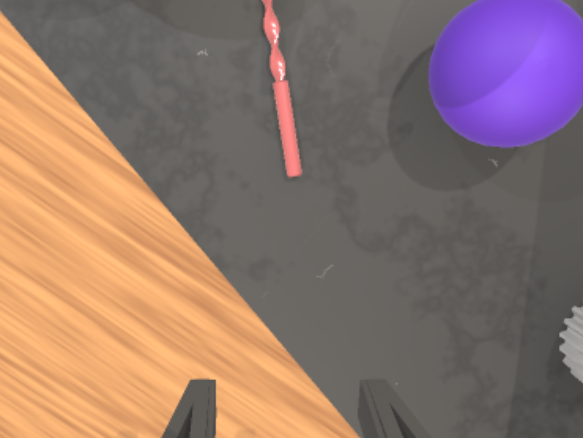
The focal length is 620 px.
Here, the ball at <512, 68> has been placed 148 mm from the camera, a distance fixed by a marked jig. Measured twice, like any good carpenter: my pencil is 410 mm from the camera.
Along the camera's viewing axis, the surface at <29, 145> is 183 mm out.
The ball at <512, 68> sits 148 mm from the camera.
